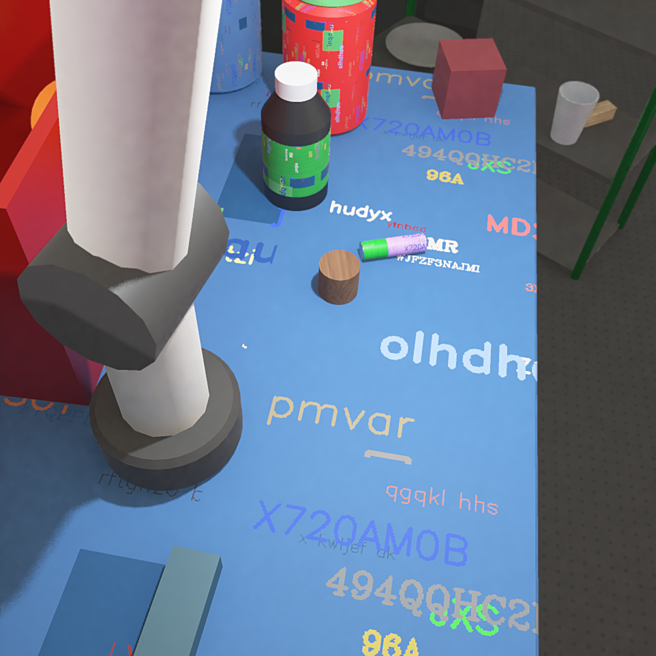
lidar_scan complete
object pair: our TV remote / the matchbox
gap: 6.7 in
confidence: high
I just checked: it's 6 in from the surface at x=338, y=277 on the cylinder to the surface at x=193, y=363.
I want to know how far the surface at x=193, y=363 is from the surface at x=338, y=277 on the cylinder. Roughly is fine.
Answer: 6 in, as you mentioned.
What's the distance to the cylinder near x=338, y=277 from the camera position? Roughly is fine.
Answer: 20 in.
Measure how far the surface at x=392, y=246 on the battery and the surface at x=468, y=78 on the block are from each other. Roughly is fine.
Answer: 8 in
